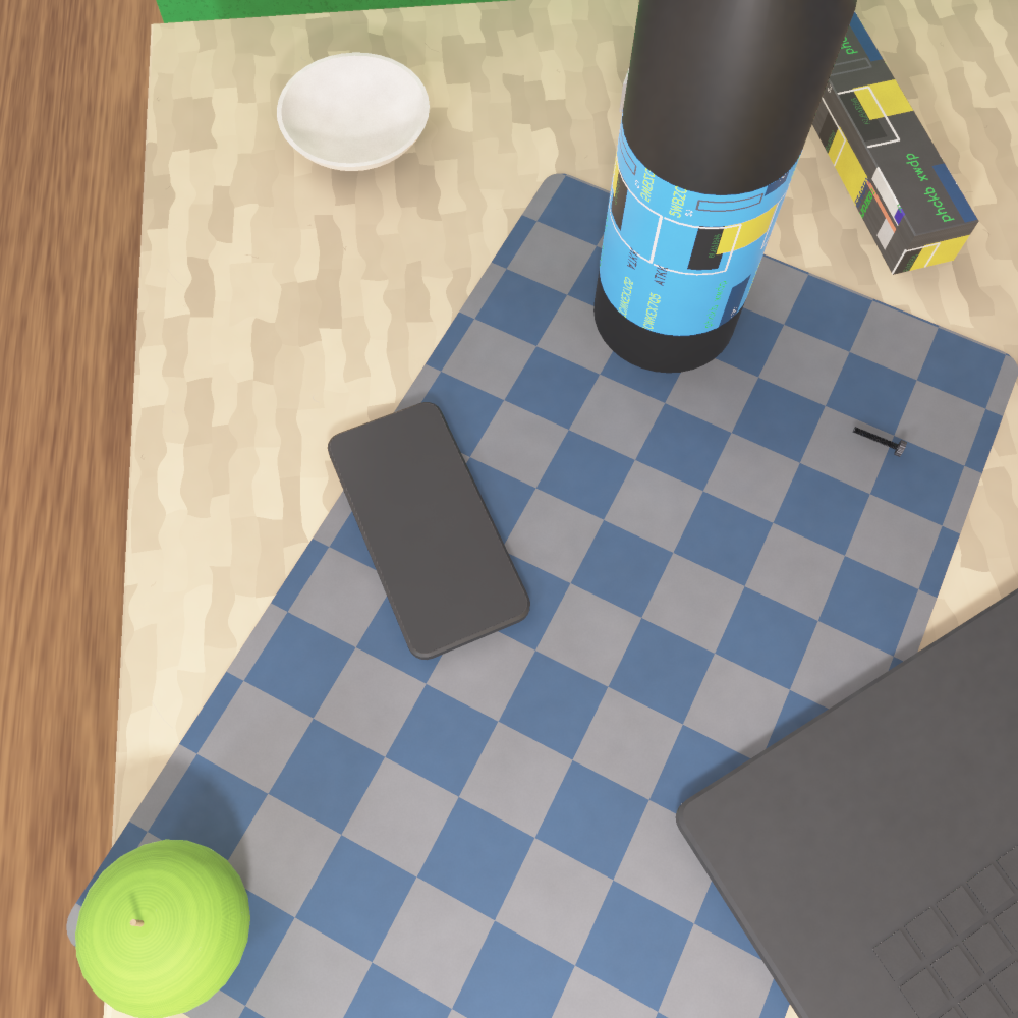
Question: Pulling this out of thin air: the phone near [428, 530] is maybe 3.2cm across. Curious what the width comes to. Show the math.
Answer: Distance ~ 56.1 cm
Edges: (369, 552), (484, 504)
Span in the image = sqrt((484 - 369)**2 + (552 - 504)**2) = 125 px
Focal length ~ 1020 px
Actual span = distance * span in the image / focal length = 56.1 * 125 / 1020 = 6.9 cm
